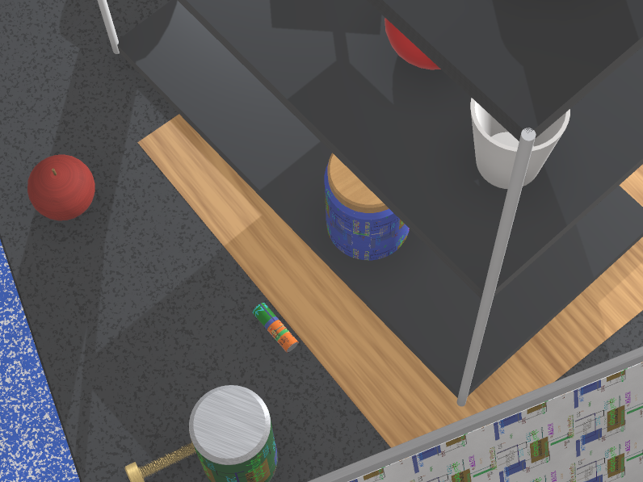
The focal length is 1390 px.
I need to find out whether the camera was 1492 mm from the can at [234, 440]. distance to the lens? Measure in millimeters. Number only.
1117

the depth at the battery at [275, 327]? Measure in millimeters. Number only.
1267

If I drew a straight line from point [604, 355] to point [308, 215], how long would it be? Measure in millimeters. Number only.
303

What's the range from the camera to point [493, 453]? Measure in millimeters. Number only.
1085

